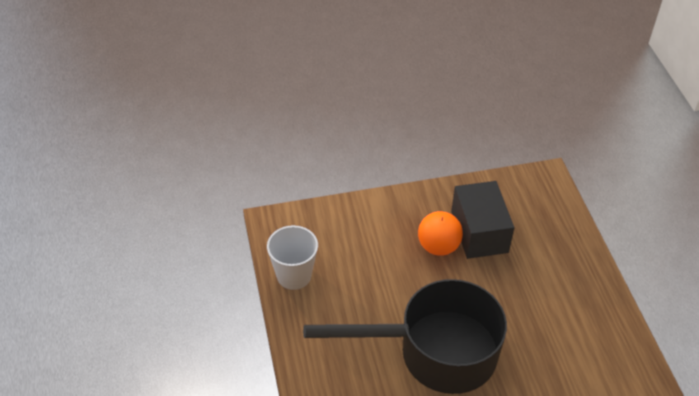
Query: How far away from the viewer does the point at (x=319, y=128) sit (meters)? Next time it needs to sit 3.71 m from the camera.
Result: 2.88 m.
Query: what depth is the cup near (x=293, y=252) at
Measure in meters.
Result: 1.71 m.
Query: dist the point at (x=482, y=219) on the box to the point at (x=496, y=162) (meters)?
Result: 1.12 m.
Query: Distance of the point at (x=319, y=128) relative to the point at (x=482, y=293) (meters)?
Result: 1.39 m.
